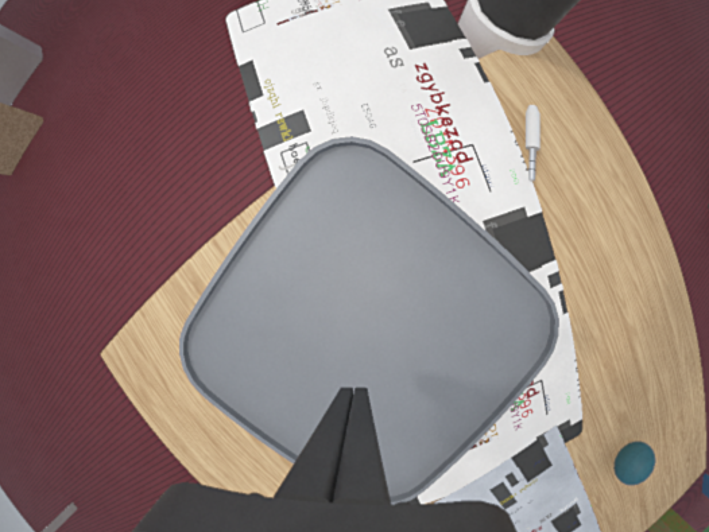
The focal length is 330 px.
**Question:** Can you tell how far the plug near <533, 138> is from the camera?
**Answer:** 0.235 meters

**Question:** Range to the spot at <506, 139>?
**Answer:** 0.248 meters

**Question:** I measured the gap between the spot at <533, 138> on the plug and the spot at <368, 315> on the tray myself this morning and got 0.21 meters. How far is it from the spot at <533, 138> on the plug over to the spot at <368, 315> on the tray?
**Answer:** 0.21 meters

